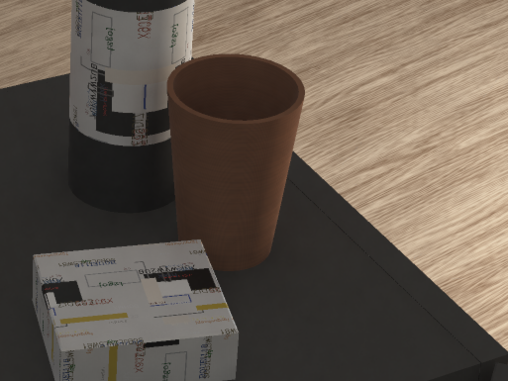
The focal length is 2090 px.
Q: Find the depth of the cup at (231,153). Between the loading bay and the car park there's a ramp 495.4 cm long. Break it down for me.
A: Actual span ≈ 10.4 cm
Edges: (233, 54), (249, 267)
Span in pixels = √((249 - 233)² + (267 - 54)²) = 214 px
Depth = focal length · actual span / span in pixels = 2090 · 10.4 / 214 = 101.6 cm
